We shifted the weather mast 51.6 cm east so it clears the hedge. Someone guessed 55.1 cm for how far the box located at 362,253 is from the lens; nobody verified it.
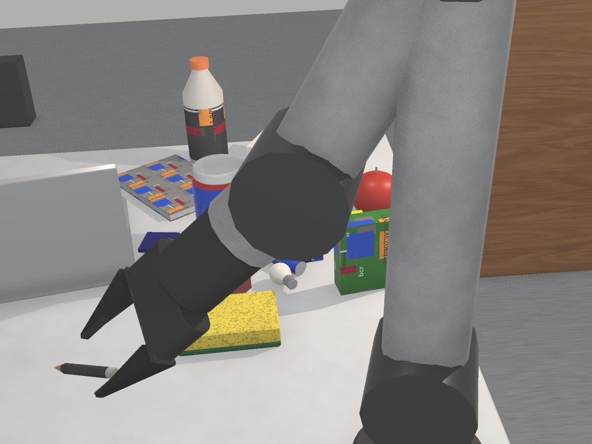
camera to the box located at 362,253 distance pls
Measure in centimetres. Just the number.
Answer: 91.7
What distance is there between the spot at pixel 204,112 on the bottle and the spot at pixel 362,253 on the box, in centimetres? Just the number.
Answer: 43.1
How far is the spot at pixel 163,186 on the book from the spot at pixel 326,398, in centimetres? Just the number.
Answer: 52.8
